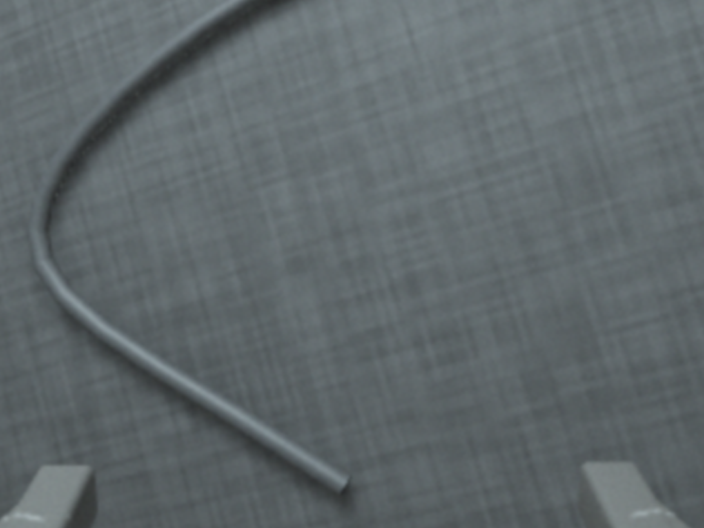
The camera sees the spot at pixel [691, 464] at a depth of 9 inches.
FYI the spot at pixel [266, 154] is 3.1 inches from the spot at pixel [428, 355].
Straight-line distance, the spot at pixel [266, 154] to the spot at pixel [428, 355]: 3.1 inches.
